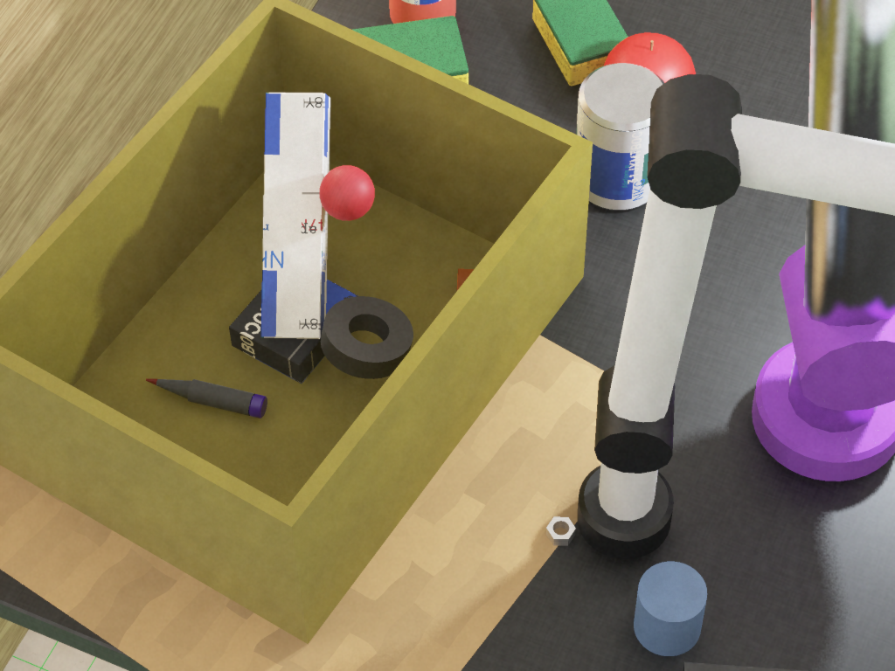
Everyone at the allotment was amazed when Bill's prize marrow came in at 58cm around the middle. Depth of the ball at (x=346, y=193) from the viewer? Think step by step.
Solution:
Real span ≈ 4.1 cm
Edge pixels: (327, 173), (366, 212)
Apparent span = √((366 − 327)² + (212 − 173)²) = 55 px
Focal length ≈ 2140 px
Distance = focal length × real span / apparent span = 2140 × 4.1 / 55 = 159.5 cm
